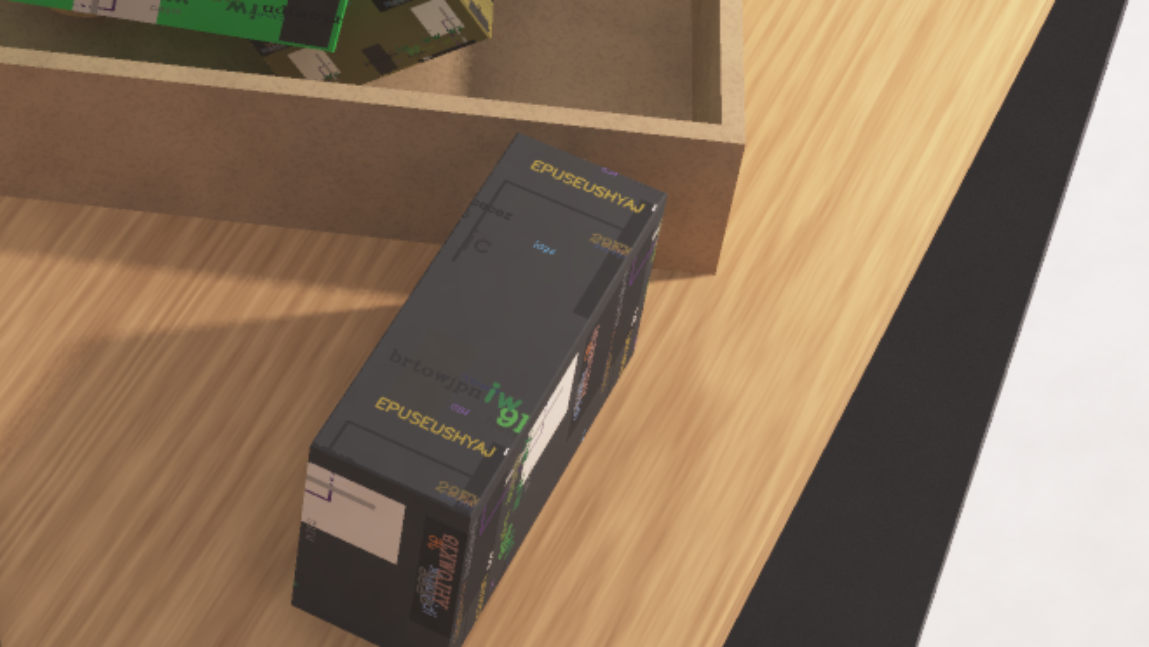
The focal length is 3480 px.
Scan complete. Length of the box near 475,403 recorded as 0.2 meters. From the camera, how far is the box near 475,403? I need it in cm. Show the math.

Real size = 20.0 cm (as stated)
Edges: (338, 626), (607, 169)
Size in the image = sqrt((607 - 338)^2 + (626 - 169)^2) = 530 px
Depth = focal length * real size / size in the image = 3480 * 20.0 / 530 = 131.3 cm
